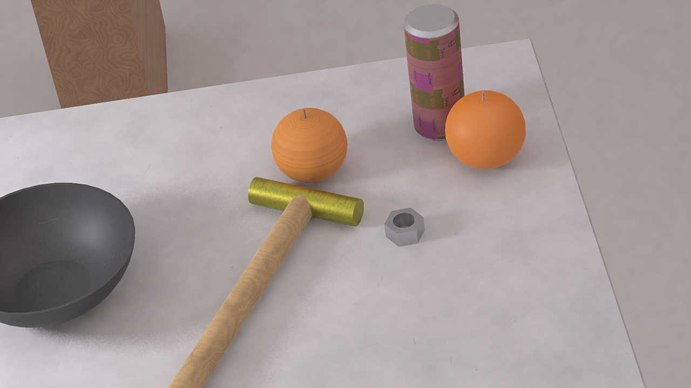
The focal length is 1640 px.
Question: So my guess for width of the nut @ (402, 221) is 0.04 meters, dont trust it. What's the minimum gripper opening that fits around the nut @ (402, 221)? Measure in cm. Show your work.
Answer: Distance ≈ 152.3 cm
Edge pixels: (385, 230), (424, 223)
Span in the image = √((424 - 385)² + (230 - 223)²) = 40 px
Real span = distance · span in the image / focal length = 152.3 · 40 / 1640 = 3.7 cm
